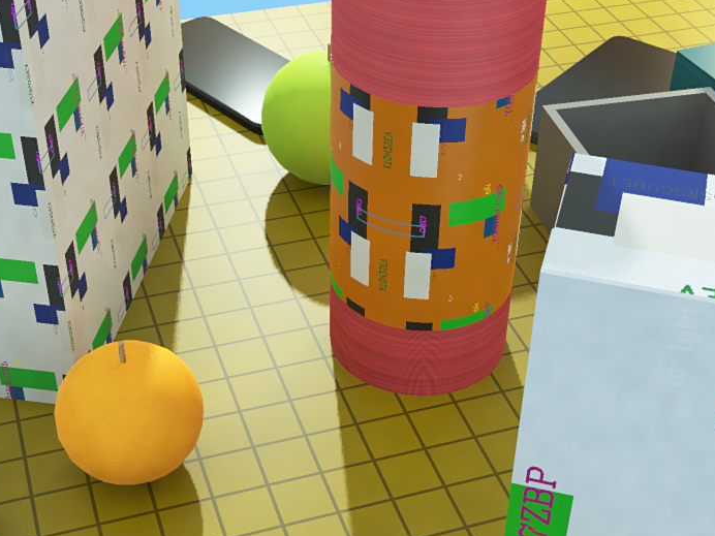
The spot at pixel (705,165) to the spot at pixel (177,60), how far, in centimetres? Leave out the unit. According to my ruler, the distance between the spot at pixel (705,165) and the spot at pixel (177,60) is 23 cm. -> 23
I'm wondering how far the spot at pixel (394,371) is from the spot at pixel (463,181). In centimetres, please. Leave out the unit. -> 8.3
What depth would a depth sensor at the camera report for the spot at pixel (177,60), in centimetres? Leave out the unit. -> 51.7
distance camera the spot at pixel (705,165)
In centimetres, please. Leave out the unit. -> 53.7
